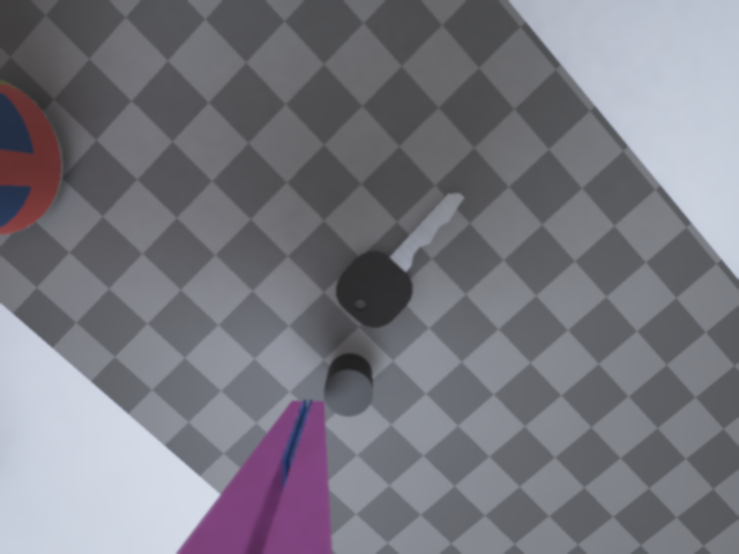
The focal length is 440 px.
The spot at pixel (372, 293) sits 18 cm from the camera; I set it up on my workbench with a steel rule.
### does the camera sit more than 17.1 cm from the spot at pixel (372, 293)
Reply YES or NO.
YES

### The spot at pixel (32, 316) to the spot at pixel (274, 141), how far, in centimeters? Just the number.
12.6

